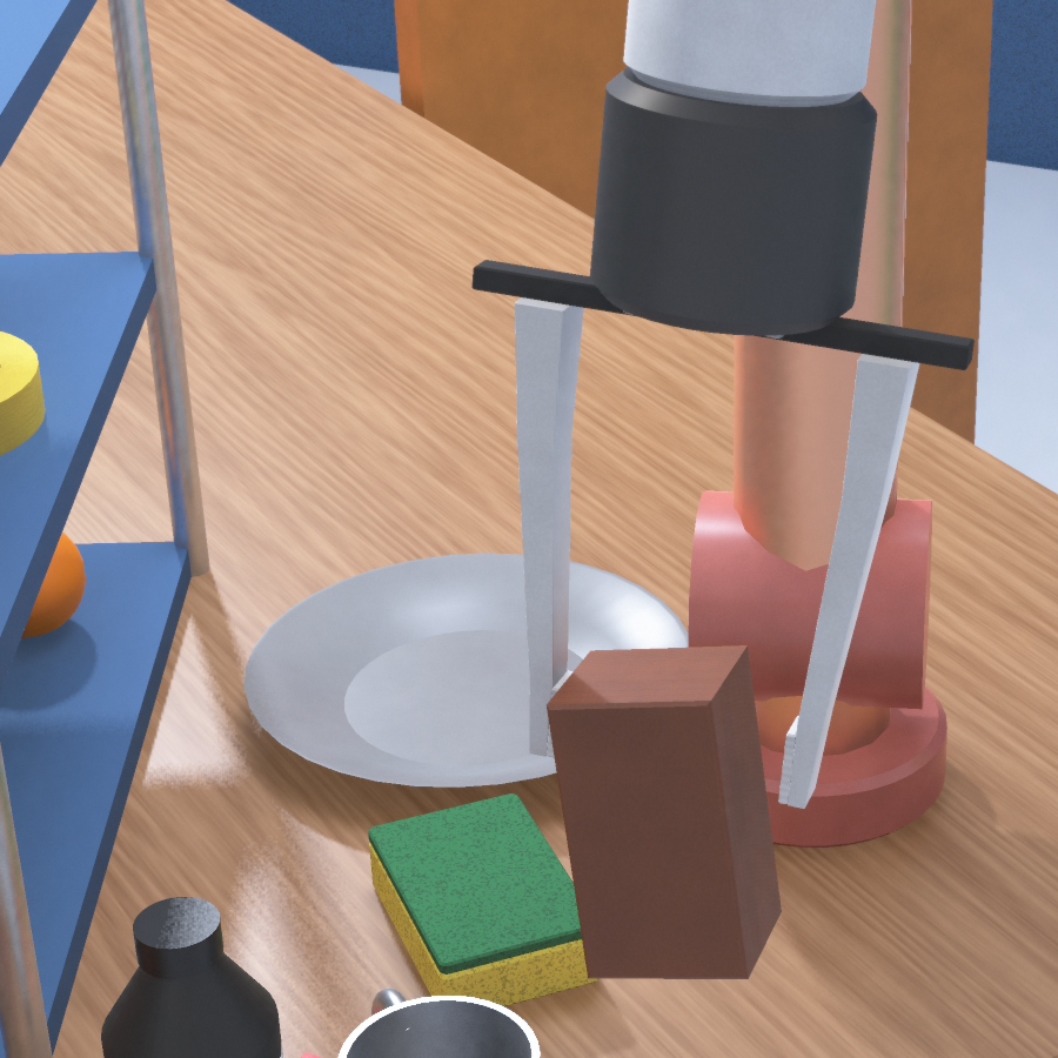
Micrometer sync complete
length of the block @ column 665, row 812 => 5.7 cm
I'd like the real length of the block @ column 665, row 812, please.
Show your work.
True span ≈ 5.7 cm (from the question)
No estimate is needed, so the answer is 5.7 cm.
